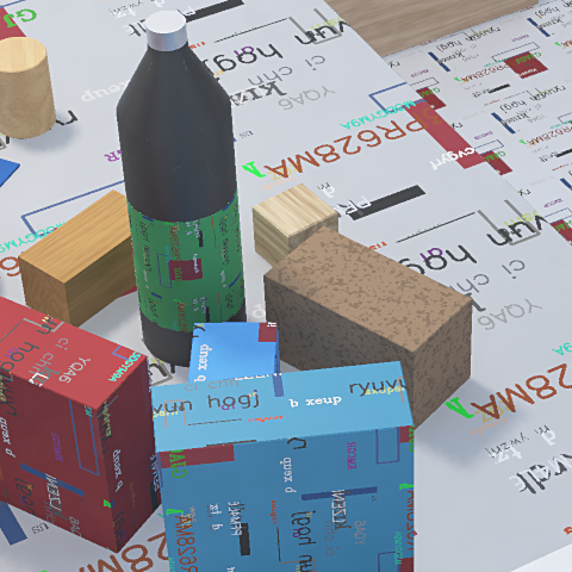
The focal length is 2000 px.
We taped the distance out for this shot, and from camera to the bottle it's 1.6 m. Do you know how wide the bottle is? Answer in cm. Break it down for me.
Depth = 160.0 cm (your figure)
Opposite edges: (126, 194), (236, 181)
Size in pixels = √((236 − 126)² + (194 − 181)²) = 111 px
Real size = depth × size in pixels / focal length = 160.0 × 111 / 2000 = 8.9 cm
